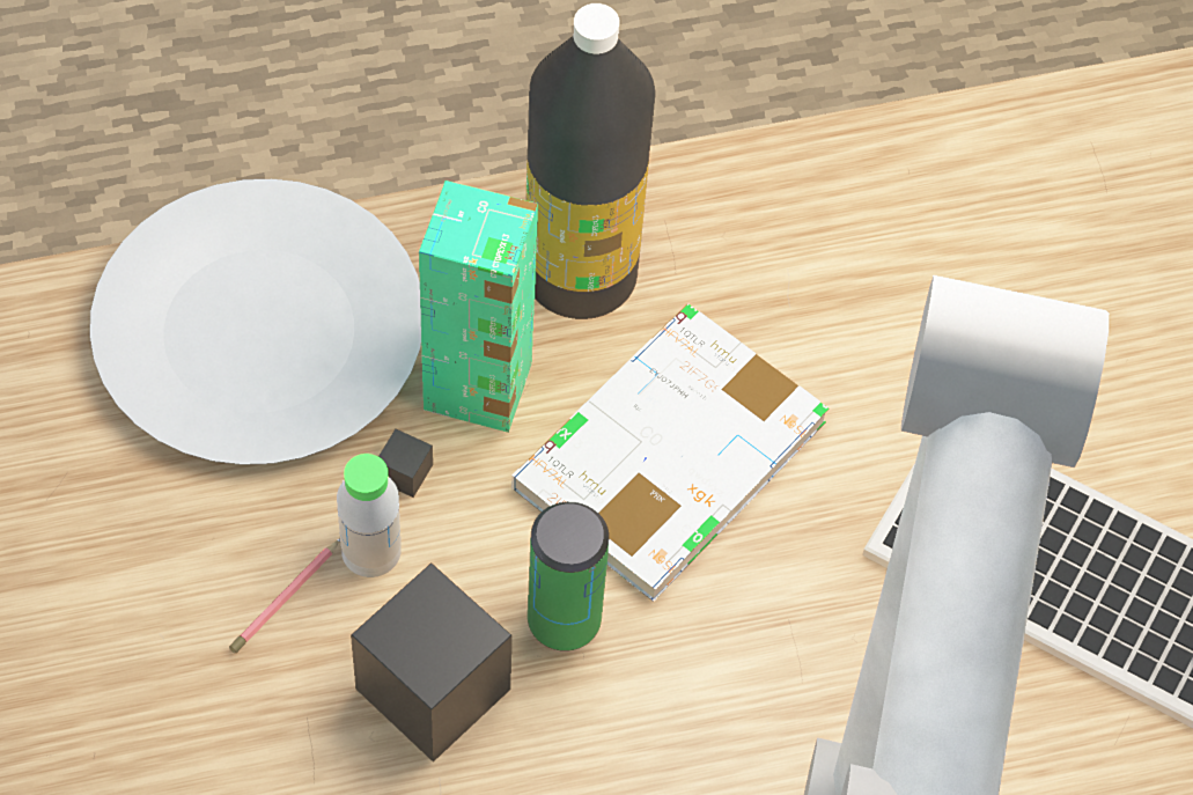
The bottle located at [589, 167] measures 0.09 m across.
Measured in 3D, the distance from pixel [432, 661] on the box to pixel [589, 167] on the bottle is 0.36 m.
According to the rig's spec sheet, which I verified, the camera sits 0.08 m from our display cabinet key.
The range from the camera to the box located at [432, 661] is 1.79 m.
